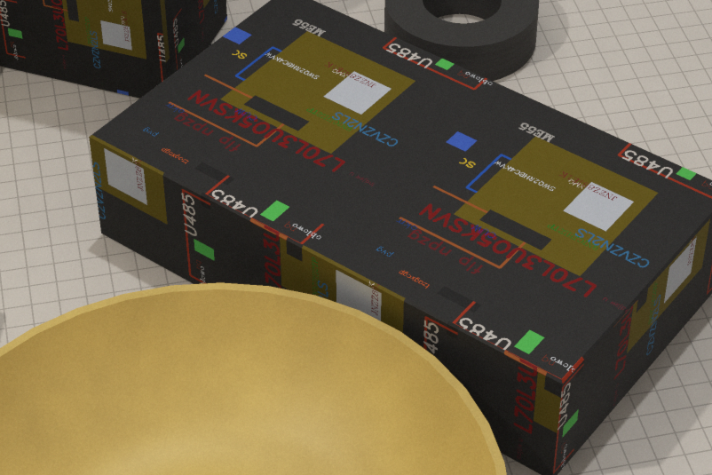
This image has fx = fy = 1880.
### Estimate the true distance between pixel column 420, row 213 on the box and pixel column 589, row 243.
2.2 inches

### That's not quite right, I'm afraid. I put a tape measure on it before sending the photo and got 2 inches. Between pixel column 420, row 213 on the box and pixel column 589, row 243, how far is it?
2 inches

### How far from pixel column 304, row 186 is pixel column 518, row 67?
5.4 inches

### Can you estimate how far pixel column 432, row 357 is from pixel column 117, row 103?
7.4 inches

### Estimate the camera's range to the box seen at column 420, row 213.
21.9 inches

